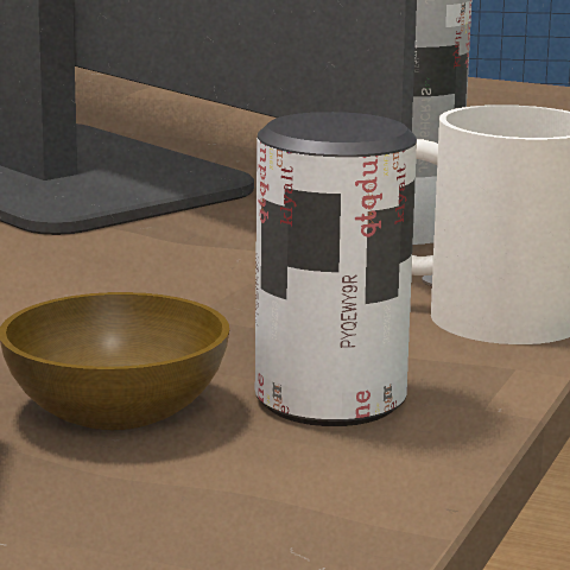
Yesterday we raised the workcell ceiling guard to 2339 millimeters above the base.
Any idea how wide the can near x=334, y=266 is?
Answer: The can near x=334, y=266: about 64 millimeters.
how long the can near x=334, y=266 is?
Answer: My estimate is 133 millimeters.
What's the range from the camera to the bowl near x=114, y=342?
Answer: The depth is 715 millimeters.
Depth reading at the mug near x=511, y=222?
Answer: 761 millimeters from the camera.
